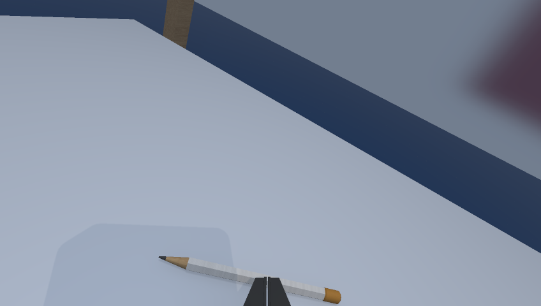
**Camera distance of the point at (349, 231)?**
Looks like 23.1 centimetres.

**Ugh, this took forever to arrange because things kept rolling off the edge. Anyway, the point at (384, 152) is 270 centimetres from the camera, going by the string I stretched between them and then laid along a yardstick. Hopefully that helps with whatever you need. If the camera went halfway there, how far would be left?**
That would be 135 centimetres.

